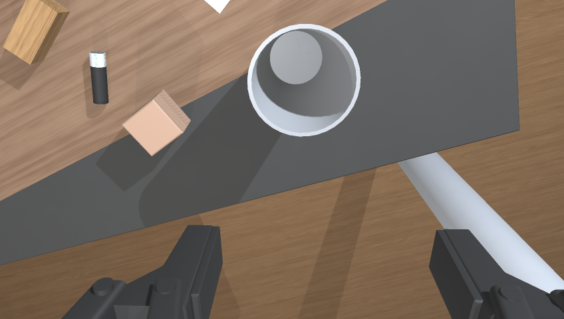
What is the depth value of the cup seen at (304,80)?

Depth: 0.395 m.

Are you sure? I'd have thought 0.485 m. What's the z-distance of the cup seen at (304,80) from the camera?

About 0.395 m.

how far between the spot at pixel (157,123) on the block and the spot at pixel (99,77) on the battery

Roughly 0.075 m.

